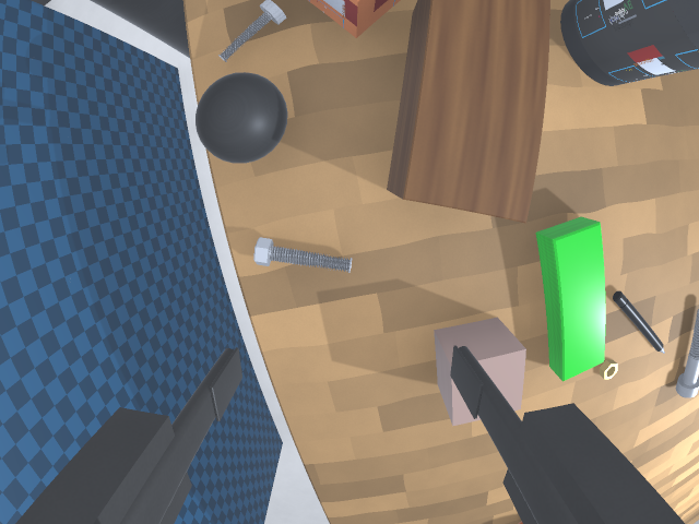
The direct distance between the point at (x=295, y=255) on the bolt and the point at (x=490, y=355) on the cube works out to 107 millimetres.
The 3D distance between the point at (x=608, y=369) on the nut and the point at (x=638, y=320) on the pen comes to 44 millimetres.
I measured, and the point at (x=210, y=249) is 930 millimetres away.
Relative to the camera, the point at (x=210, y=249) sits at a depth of 930 millimetres.
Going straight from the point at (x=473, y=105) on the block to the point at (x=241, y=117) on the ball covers 94 millimetres.
